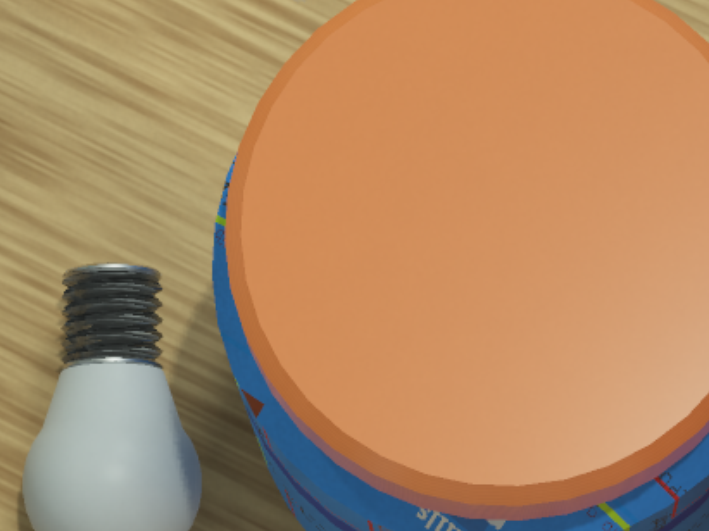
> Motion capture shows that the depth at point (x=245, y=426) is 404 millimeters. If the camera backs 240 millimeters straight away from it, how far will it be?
644 millimeters
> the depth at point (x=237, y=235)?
337 millimeters
